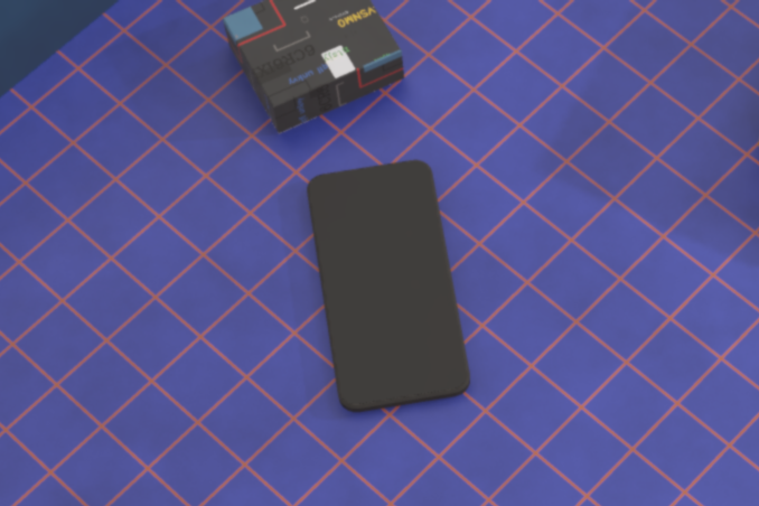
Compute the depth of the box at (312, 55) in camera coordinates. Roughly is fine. 44 inches
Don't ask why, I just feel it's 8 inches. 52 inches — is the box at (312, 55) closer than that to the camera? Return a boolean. true
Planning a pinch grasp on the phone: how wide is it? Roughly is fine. 3 inches
